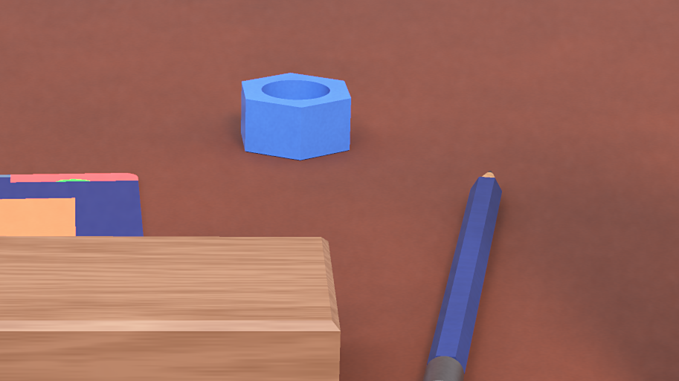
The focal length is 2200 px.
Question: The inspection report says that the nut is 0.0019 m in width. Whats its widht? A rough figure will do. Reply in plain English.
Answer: 0.0019 m can't be right. It looks like about 0.03 m.

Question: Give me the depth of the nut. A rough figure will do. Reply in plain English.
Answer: Around 0.53 m.

